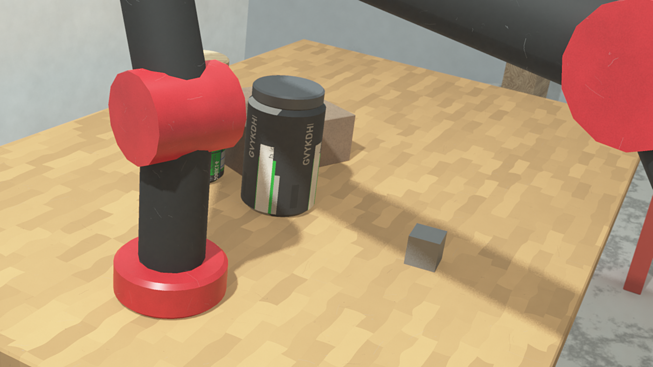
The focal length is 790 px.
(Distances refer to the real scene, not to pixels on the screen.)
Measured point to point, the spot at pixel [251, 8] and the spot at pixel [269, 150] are 301.4cm apart.
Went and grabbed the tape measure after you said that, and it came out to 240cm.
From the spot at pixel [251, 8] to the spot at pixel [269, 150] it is 240cm.
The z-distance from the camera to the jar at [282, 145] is 65.9cm.
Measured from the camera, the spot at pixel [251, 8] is 296.7cm away.
